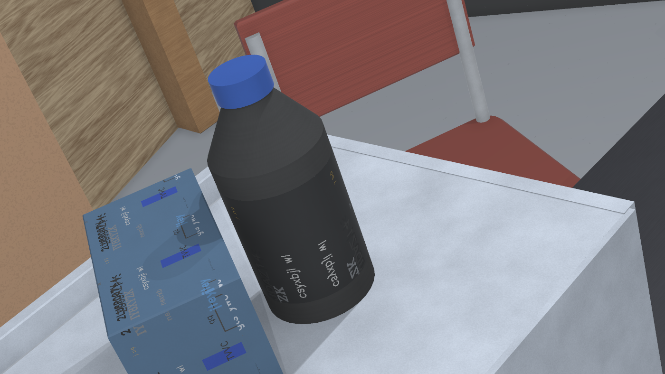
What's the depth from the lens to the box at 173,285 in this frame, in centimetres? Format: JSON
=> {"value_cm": 45.9}
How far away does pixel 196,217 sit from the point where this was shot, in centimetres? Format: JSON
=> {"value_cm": 50.4}
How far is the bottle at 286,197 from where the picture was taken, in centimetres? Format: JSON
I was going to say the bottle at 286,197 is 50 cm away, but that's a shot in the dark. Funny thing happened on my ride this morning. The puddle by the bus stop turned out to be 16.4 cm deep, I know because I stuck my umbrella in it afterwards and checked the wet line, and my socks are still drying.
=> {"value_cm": 49.2}
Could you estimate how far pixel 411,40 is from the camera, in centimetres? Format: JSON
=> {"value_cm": 186.2}
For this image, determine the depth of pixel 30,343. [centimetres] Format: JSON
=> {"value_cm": 65.2}
